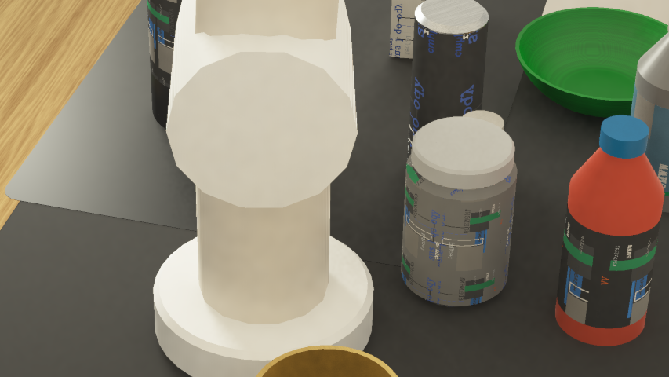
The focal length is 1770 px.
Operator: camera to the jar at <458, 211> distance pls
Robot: about 114.8 centimeters
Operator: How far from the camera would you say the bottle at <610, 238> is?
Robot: about 112 centimeters
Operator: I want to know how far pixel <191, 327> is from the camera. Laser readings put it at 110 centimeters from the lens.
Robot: 110 centimeters
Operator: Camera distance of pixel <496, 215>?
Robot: about 113.2 centimeters
